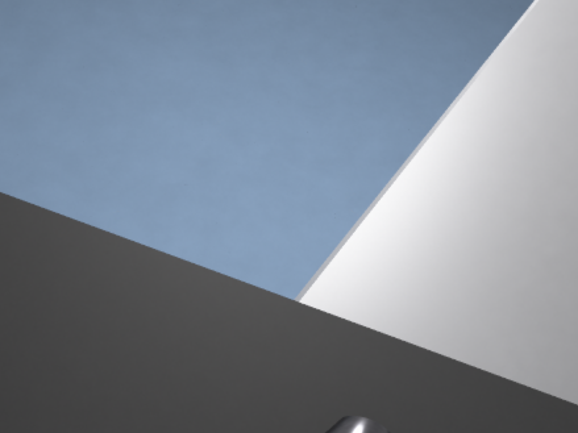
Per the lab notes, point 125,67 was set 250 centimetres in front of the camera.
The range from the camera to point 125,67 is 250 centimetres.
